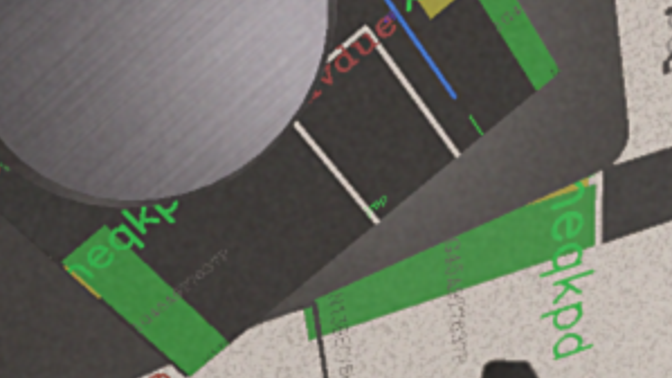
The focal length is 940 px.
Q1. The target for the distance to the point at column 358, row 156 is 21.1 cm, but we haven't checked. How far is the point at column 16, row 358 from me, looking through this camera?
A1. 28.5 cm

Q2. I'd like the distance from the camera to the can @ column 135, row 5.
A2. 18.5 cm

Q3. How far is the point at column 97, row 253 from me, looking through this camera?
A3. 24.7 cm

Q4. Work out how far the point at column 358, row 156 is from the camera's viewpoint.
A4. 26.6 cm

